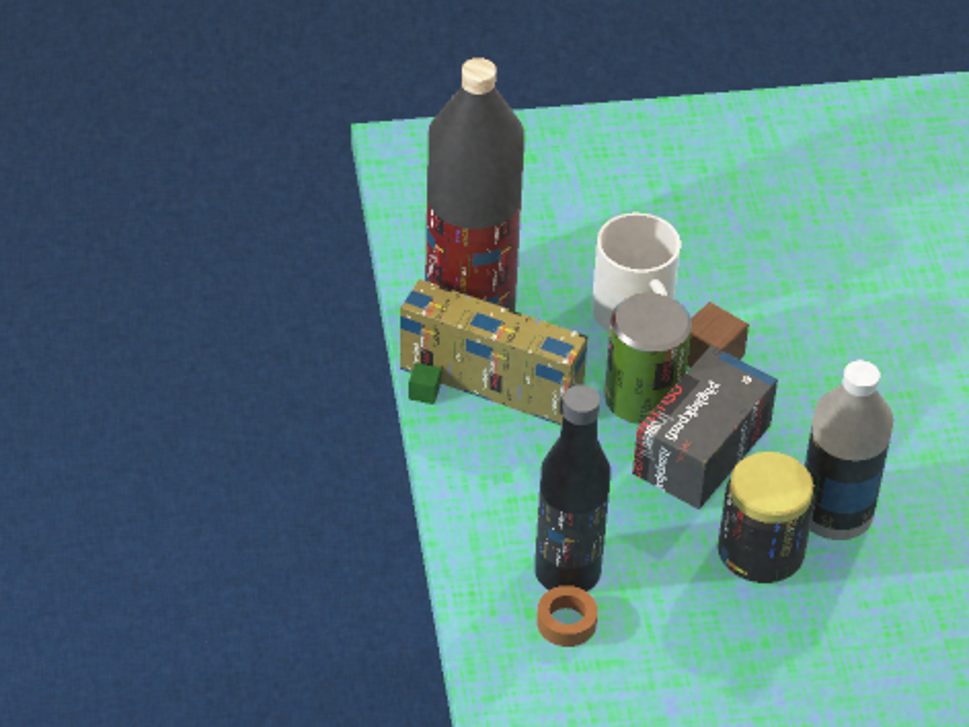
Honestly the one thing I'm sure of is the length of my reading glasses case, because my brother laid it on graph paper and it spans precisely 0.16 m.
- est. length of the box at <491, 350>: 0.2 m
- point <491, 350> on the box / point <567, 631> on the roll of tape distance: 0.3 m
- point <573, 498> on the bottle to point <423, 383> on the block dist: 0.3 m
